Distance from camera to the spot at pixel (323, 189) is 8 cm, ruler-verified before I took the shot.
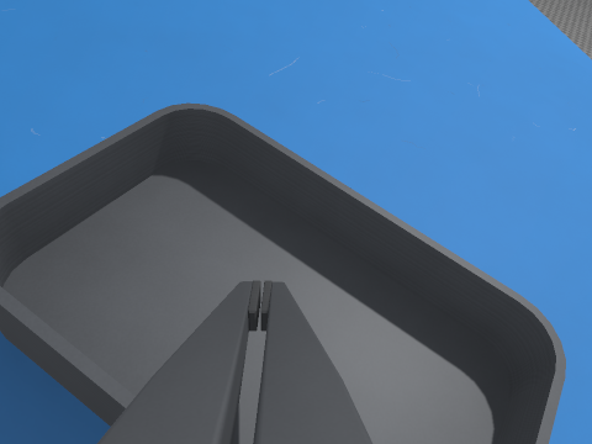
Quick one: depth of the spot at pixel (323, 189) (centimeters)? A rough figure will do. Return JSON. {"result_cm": 8}
